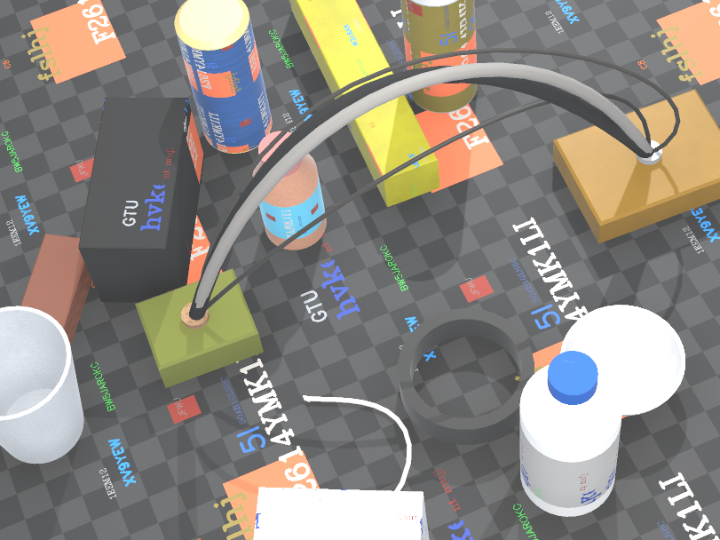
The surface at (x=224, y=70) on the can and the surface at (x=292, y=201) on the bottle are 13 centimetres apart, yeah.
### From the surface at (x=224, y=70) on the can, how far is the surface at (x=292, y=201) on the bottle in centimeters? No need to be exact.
13 centimetres

